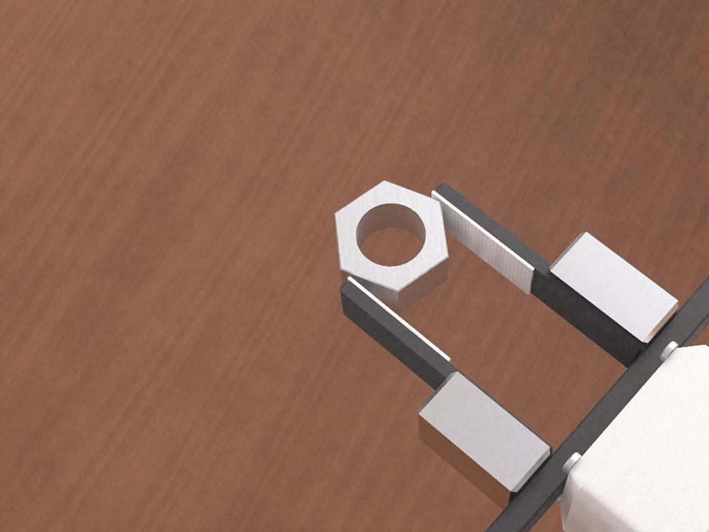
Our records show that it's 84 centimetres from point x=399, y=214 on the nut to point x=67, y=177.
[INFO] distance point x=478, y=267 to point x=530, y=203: 6.9 centimetres
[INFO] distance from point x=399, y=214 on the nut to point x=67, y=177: 84 centimetres
